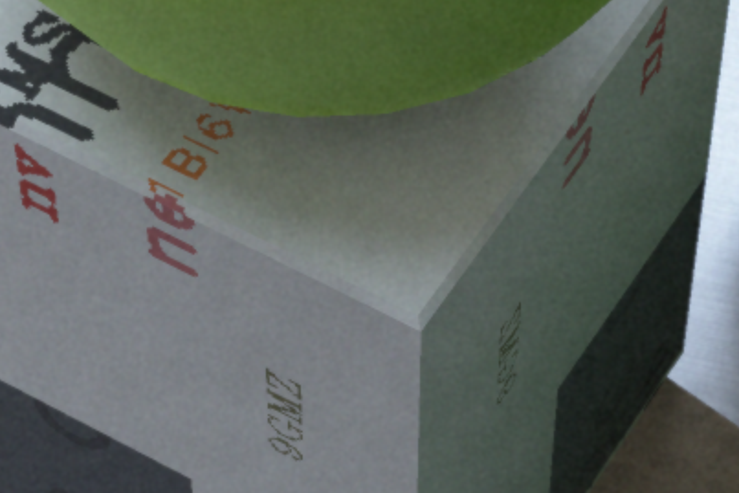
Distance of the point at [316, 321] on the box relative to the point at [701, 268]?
13.3 cm
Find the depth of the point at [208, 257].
30 cm
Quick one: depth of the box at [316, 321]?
29.7 cm
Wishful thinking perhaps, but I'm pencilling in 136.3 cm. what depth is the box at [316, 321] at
29.7 cm
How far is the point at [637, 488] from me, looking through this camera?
37.2 cm
